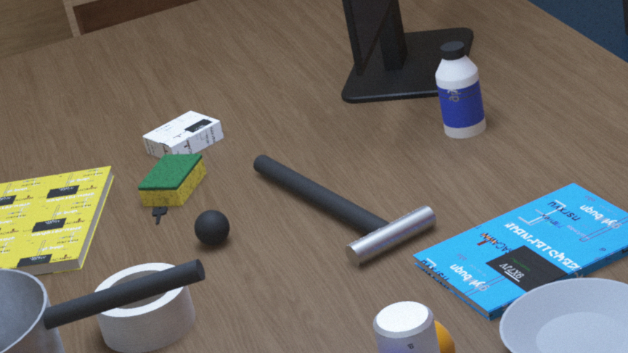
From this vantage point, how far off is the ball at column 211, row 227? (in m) 1.6
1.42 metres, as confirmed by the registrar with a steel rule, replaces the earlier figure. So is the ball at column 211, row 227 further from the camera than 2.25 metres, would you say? no
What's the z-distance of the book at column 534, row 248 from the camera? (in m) 1.3
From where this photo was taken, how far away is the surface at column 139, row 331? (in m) 1.28
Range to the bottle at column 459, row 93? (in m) 1.52
